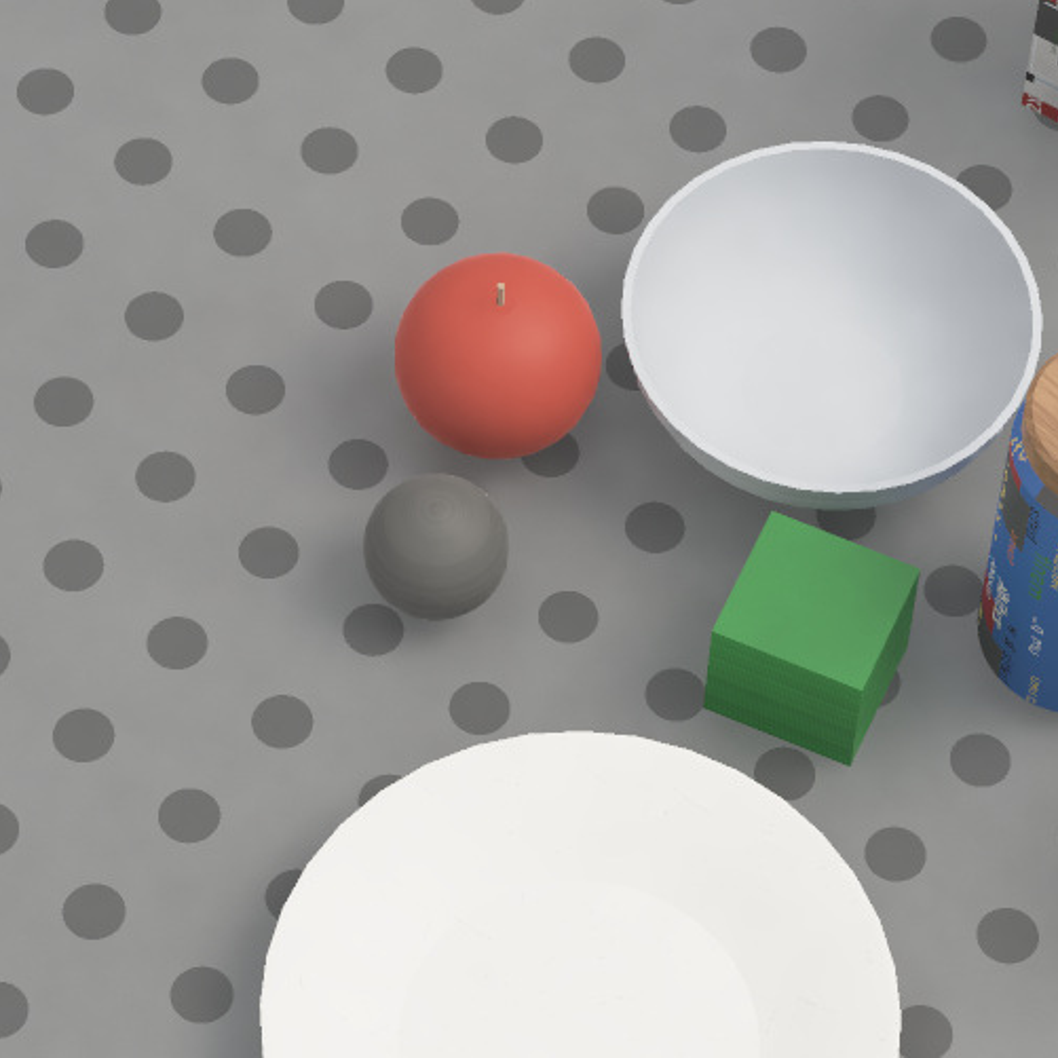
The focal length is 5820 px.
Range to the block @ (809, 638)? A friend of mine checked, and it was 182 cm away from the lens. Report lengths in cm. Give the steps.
Depth = 182.0 cm (given)
No estimate is needed, so the answer is 182.0 cm.
